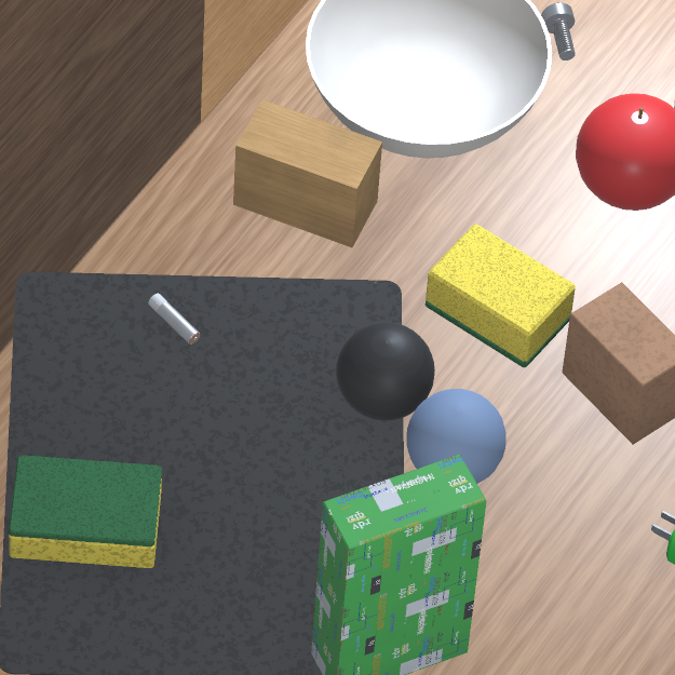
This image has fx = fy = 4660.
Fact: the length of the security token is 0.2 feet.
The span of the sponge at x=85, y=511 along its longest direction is 0.3 feet.
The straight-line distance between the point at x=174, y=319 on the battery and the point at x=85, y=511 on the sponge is 0.6 feet.
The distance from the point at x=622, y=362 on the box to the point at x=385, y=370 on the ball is 0.5 feet.
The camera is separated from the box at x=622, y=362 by 10.2 feet.
